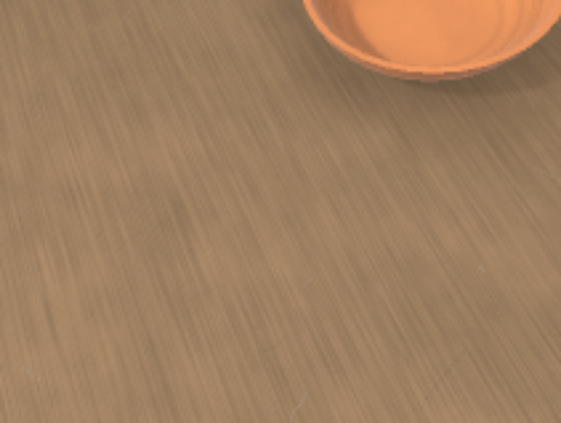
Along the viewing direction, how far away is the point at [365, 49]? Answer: Approx. 340 mm
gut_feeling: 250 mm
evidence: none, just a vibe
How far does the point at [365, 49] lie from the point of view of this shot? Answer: Approx. 340 mm
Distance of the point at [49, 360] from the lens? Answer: Approx. 269 mm
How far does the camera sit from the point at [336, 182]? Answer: Approx. 308 mm
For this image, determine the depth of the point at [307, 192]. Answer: Approx. 306 mm
